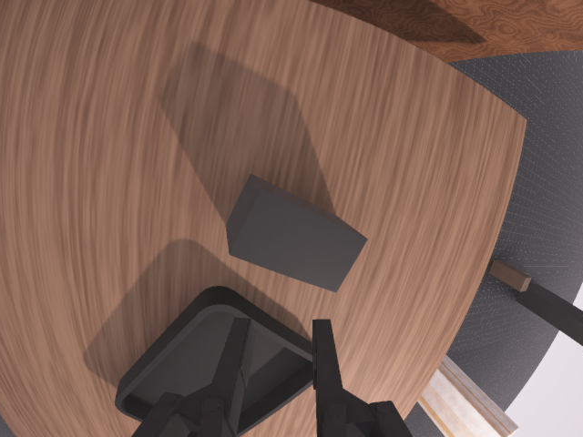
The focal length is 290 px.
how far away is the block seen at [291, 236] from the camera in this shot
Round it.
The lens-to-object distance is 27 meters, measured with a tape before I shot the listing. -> Roughly 0.19 meters. The 27 meters figure must have the wrong number or unit.
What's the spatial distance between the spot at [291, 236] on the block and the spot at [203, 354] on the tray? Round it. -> 0.18 meters.
